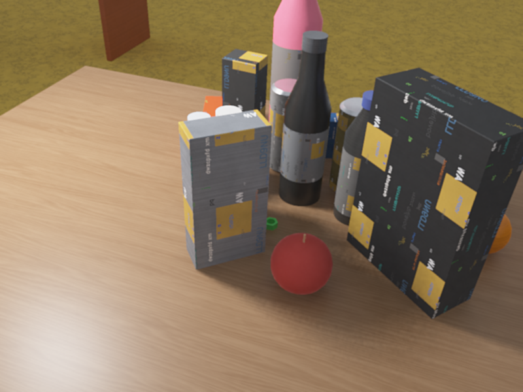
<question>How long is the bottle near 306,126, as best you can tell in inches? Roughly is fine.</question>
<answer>9 inches</answer>
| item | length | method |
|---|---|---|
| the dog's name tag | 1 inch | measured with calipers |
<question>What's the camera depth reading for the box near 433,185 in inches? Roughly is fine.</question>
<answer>20 inches</answer>
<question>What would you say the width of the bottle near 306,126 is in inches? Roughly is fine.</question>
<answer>2 inches</answer>
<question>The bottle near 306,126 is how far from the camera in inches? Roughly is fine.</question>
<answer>25 inches</answer>
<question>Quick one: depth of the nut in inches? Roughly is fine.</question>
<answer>26 inches</answer>
